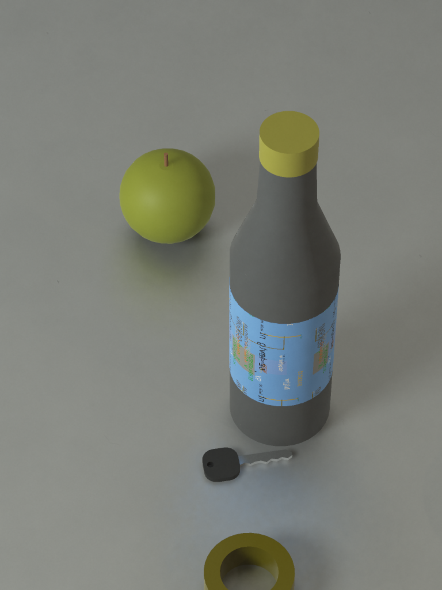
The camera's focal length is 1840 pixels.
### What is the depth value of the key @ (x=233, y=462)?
1065 mm

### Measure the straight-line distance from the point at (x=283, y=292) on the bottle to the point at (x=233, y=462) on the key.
140 mm

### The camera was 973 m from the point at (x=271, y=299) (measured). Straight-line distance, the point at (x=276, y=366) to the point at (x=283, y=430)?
61 mm

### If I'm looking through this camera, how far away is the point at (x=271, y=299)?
It looks closer to 973 mm, so I'd double-check that 973 m.

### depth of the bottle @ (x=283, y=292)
968 mm

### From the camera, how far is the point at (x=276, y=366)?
1016 mm

